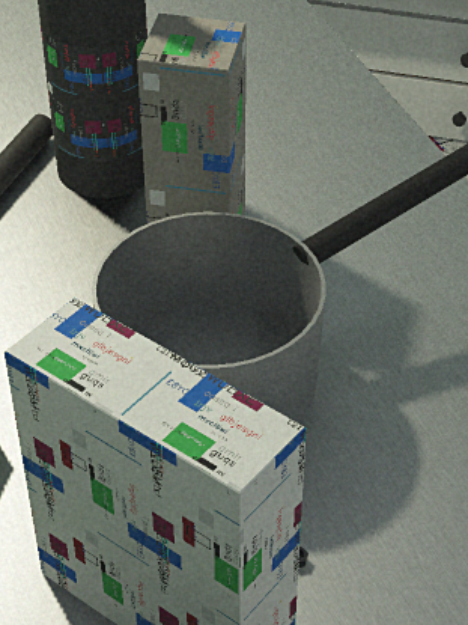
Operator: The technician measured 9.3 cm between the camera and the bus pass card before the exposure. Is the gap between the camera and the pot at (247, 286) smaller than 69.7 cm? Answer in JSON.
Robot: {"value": false}
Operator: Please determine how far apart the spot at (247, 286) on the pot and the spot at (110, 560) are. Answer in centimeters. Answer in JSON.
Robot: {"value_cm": 31.7}
